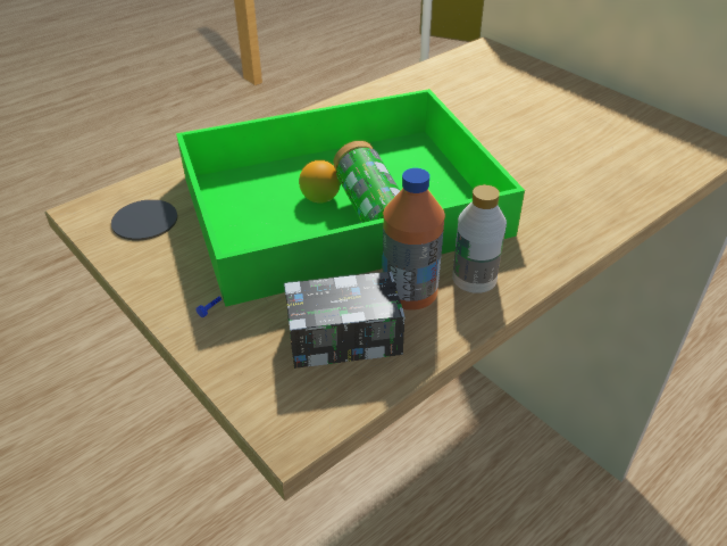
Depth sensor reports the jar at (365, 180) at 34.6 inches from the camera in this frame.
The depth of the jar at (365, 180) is 34.6 inches.
